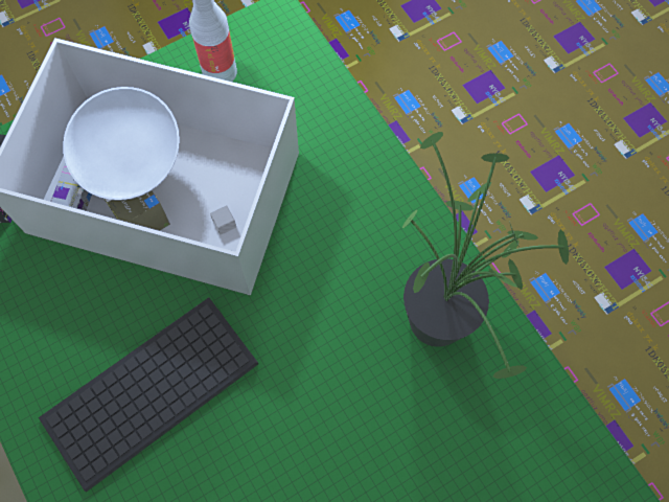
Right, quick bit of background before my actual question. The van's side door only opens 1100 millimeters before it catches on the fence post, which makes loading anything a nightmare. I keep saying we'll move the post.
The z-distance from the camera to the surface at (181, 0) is 2220 millimeters.
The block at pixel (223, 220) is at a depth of 1228 millimeters.
